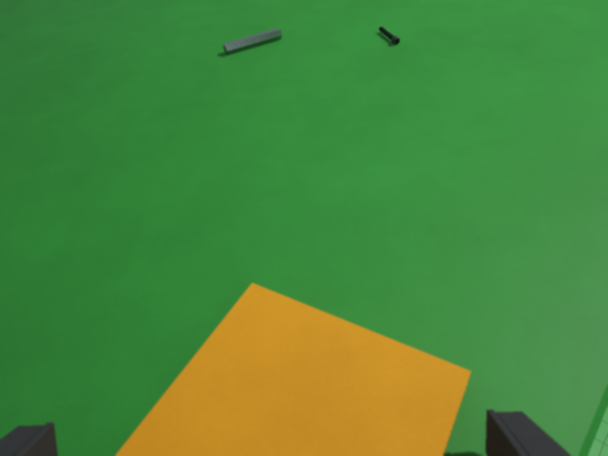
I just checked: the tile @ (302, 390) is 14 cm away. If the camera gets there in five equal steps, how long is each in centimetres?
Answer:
2.8 cm
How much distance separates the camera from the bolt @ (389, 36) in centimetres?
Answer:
About 33.2 cm
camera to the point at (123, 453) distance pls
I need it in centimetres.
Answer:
About 13.2 cm
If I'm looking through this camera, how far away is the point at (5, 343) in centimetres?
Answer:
About 17.3 cm
